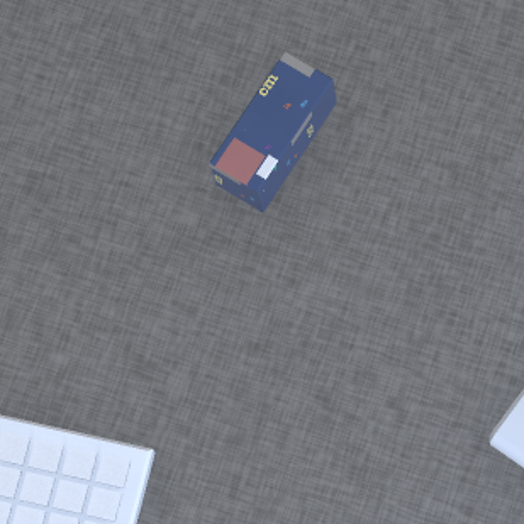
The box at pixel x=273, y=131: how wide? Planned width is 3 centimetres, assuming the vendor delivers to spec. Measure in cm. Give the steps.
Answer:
Depth ~ 145.6 cm
Edges: (245, 112), (302, 150)
Apparent span = sqrt((302 - 245)**2 + (150 - 112)**2) = 69 px
Focal length ~ 2610 px
True span = depth * apparent span / focal length = 145.6 * 69 / 2610 = 3.8 cm
